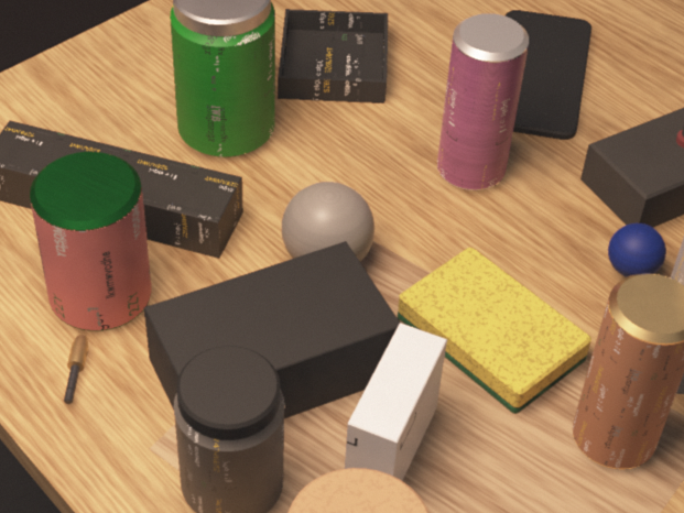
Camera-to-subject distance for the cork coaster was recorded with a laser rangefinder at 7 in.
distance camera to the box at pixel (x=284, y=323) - 34 in.
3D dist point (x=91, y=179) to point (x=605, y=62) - 19 in.
